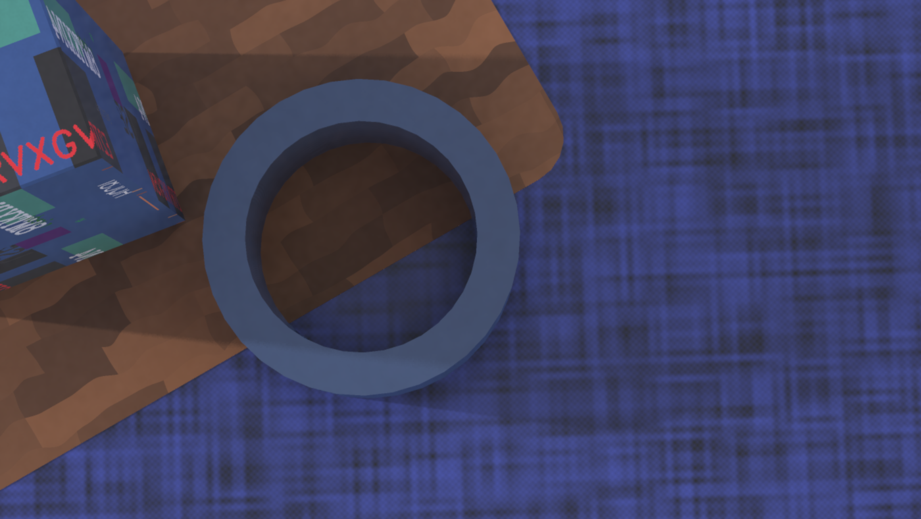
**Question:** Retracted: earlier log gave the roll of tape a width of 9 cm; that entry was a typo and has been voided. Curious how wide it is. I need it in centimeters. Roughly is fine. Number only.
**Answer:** 10

